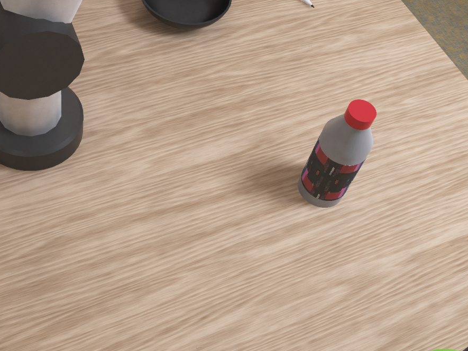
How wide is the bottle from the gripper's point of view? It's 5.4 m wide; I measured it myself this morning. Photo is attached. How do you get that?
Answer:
5.4 m can't be right, so I'll go by the picture.
Depth ~ 76.9 cm
Edge pixels: (316, 141), (362, 164)
Span in pixels = sqrt((362 - 316)**2 + (164 - 141)**2) = 51 px
Focal length ~ 710 px
Real span = depth * span in pixels / focal length = 76.9 * 51 / 710 = 5.5 cm
